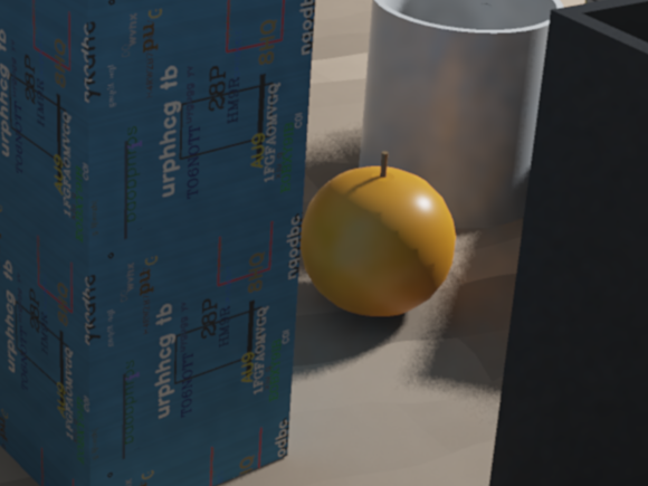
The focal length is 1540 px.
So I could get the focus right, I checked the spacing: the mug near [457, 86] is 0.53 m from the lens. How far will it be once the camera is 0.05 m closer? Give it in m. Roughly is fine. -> 0.48 m
